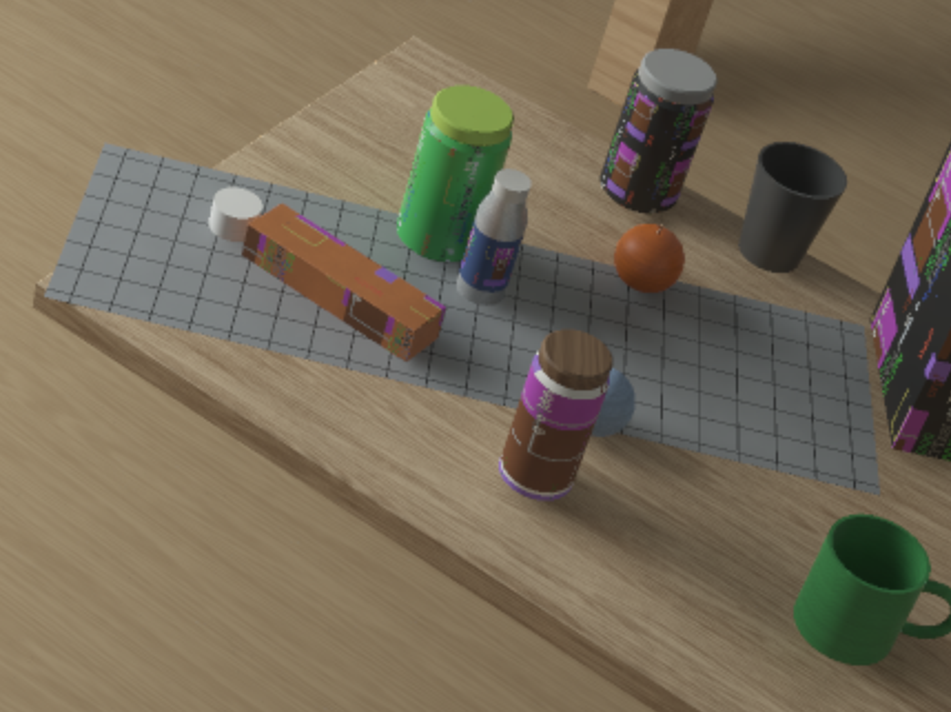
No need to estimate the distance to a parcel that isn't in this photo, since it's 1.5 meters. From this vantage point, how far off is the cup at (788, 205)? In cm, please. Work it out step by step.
Real size ~ 11.6 cm
Edges: (777, 271), (808, 148)
Size in the image = sqrt((808 - 777)**2 + (271 - 148)**2) = 127 px
Focal length ~ 2160 px
Distance = focal length * real size / size in the image = 2160 * 11.6 / 127 = 197.3 cm
